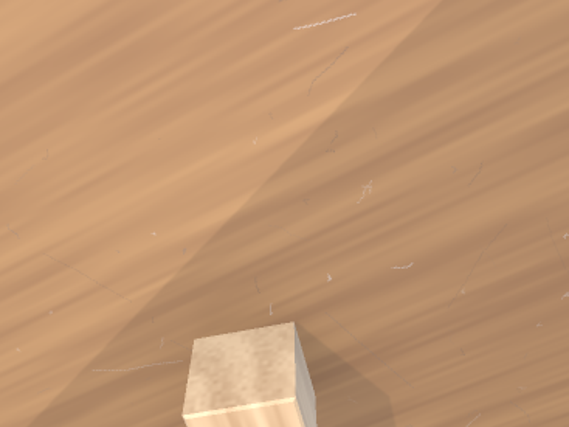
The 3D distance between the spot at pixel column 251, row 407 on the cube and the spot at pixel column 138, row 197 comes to 65 mm.
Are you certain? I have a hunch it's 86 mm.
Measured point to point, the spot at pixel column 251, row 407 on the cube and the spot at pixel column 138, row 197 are 65 mm apart.
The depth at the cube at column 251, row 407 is 188 mm.
